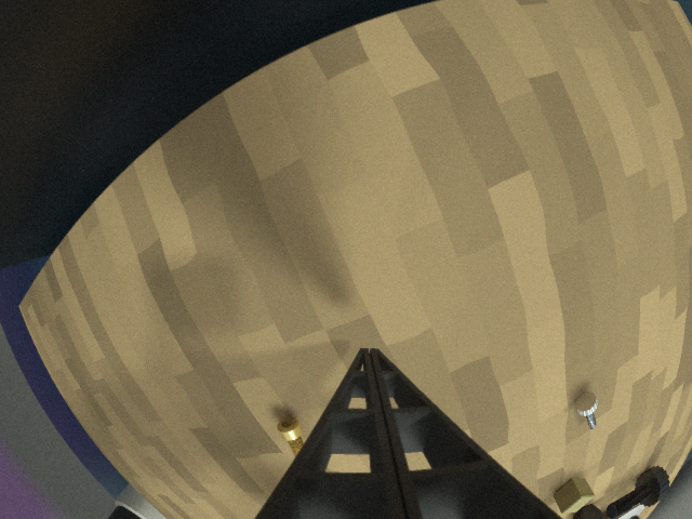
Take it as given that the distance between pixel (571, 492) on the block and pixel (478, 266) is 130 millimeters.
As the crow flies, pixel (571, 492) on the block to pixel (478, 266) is 130 millimeters.
